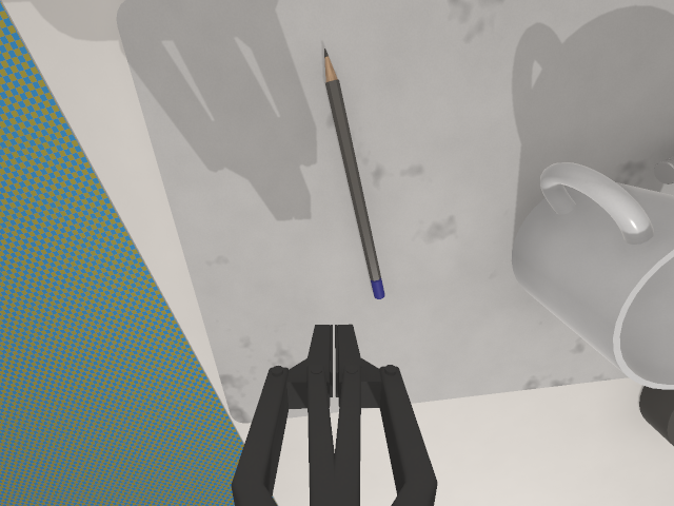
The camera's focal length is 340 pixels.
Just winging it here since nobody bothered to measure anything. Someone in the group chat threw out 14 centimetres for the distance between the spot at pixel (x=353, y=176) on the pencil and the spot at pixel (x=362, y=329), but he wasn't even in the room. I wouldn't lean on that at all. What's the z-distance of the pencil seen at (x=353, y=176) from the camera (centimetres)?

about 18.5 centimetres

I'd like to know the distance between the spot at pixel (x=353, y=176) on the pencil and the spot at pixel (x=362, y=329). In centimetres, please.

about 10.7 centimetres

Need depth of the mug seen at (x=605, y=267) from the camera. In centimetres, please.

about 15 centimetres

